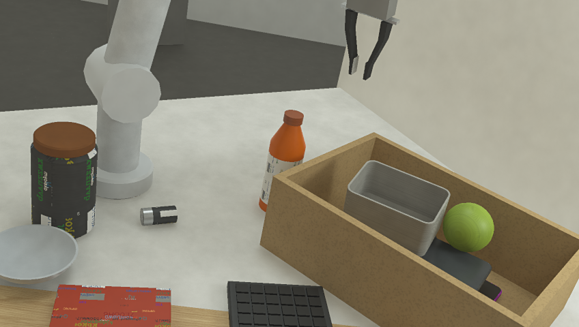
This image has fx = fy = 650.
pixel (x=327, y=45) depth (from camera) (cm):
378.9
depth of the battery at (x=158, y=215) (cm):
94.8
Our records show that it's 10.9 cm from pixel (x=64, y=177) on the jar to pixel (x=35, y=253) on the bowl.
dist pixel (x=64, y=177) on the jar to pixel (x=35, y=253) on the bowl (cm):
10.9
